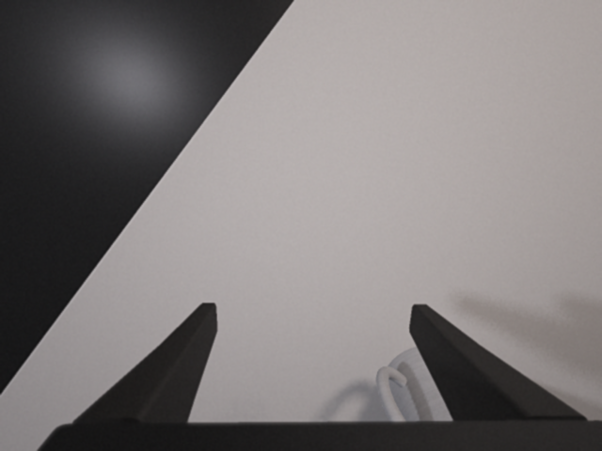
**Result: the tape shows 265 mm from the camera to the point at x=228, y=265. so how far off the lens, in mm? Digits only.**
265

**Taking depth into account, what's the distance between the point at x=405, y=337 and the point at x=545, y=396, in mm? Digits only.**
227

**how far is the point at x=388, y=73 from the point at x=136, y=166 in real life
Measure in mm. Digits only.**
1027

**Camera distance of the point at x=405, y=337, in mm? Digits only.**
287

